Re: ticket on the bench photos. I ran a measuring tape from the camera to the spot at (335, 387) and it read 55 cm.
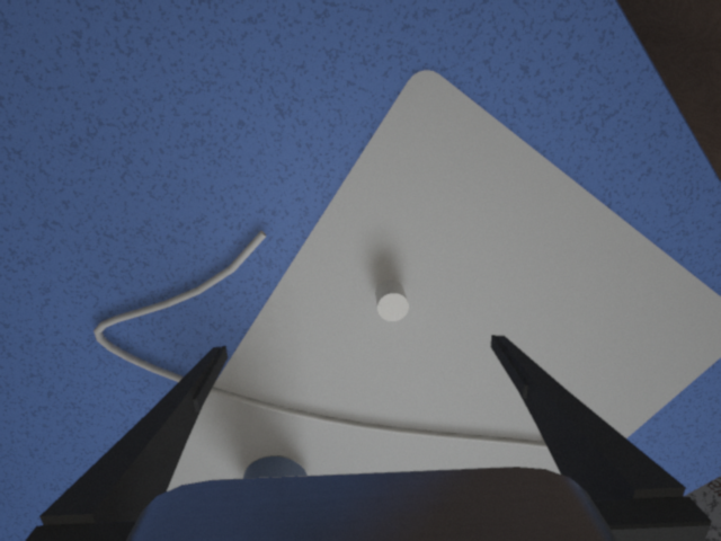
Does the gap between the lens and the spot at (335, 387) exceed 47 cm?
yes
